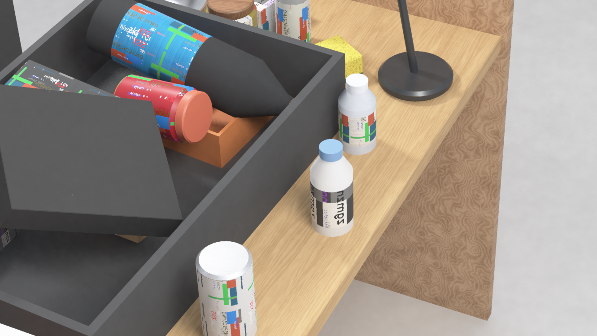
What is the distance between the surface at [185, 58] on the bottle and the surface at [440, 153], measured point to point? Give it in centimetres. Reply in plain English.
Going straight from the surface at [185, 58] on the bottle to the surface at [440, 153] covers 61 cm.
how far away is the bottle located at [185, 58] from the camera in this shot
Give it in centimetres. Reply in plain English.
The camera depth at the bottle located at [185, 58] is 200 cm.
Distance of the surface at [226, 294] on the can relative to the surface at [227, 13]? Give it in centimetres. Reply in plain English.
Taking depth into account, the surface at [226, 294] on the can and the surface at [227, 13] are 55 cm apart.
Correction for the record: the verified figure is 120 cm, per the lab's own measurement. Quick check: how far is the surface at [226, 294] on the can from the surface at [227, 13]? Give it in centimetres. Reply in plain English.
The segment joining the surface at [226, 294] on the can and the surface at [227, 13] has a length of 120 cm.
